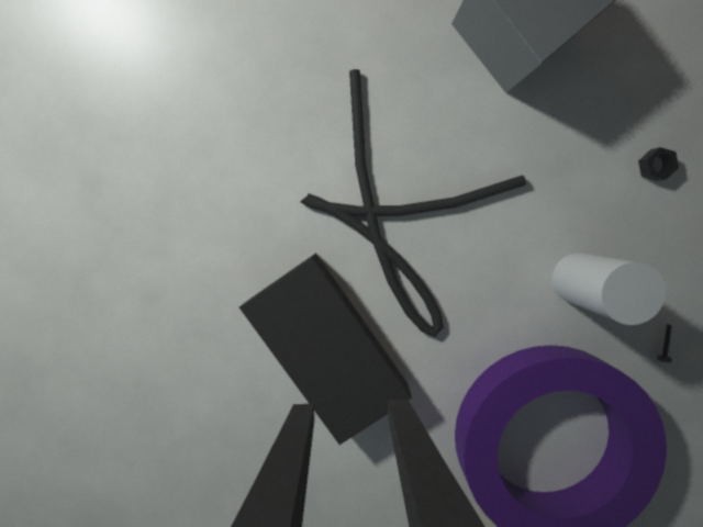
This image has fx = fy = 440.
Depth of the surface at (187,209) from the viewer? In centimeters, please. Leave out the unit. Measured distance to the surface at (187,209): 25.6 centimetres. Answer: 25.6
